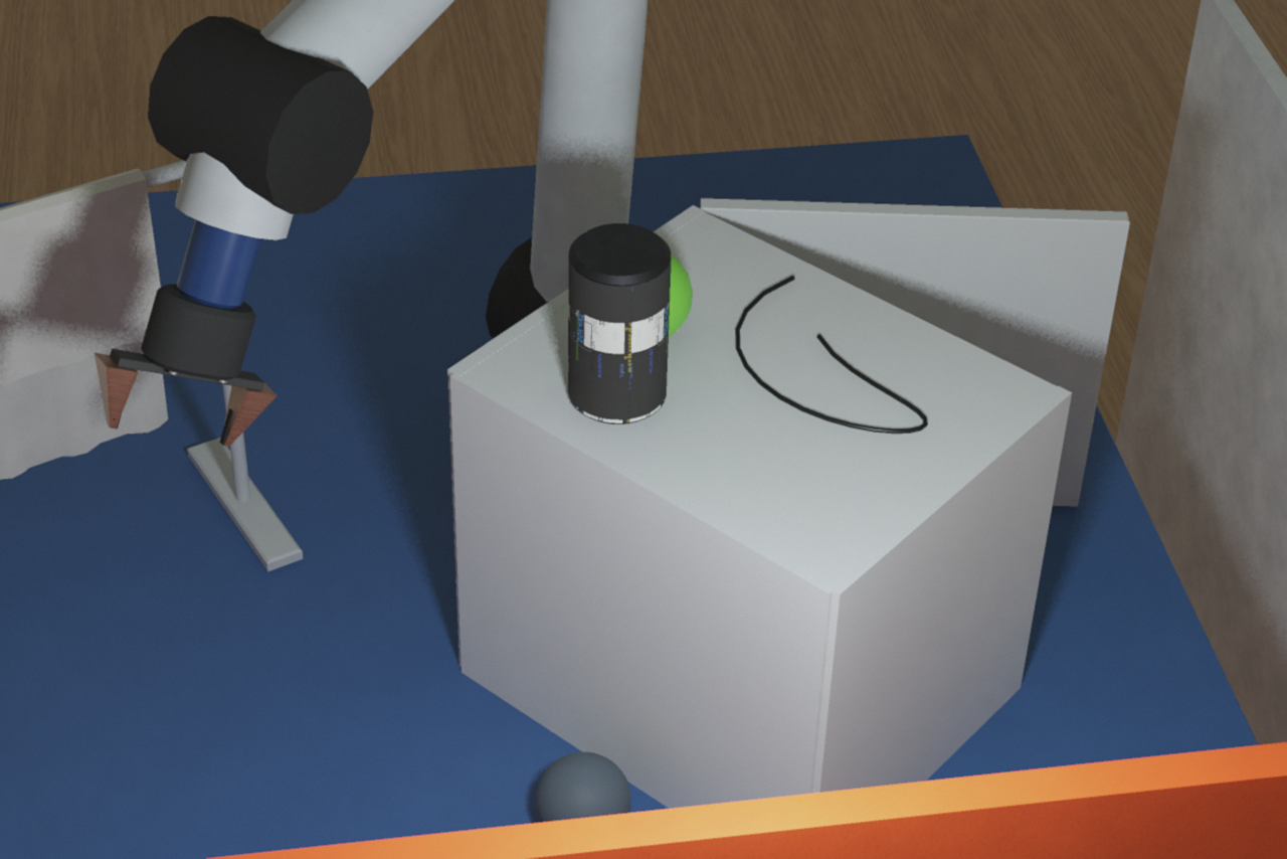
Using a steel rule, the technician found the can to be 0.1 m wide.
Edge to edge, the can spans 0.1 m.
